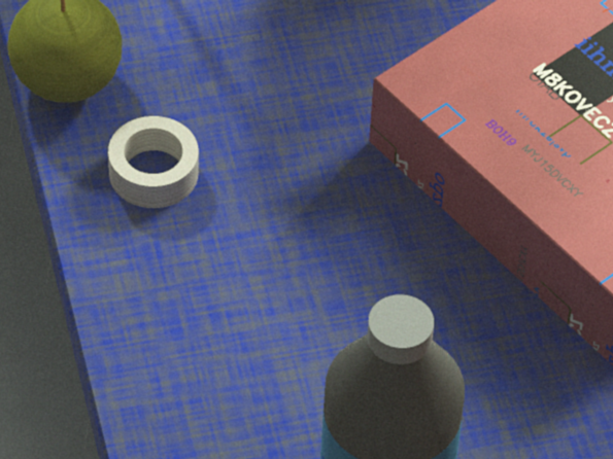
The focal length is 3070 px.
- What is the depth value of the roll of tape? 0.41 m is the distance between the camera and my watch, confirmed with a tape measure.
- 1.68 m
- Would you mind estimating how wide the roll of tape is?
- 0.05 m
